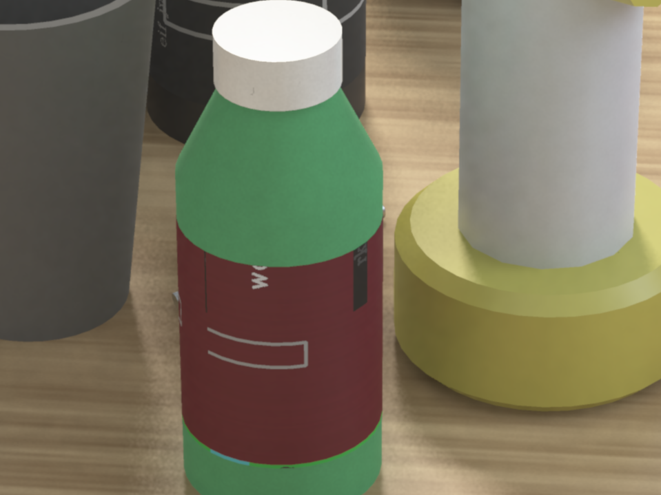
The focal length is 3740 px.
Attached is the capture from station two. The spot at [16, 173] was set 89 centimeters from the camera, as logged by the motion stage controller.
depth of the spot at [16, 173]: 89 centimeters
